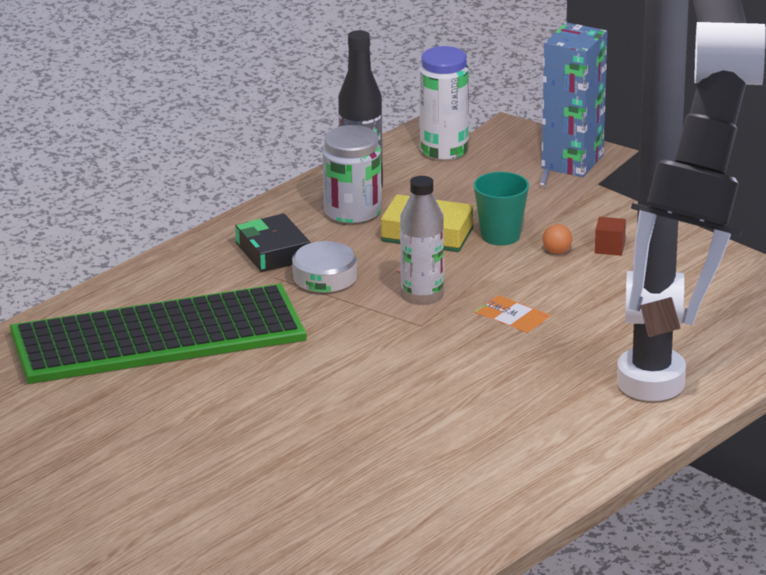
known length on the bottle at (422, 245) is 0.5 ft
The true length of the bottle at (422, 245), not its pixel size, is 0.5 ft.
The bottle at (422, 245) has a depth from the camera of 10.6 ft.
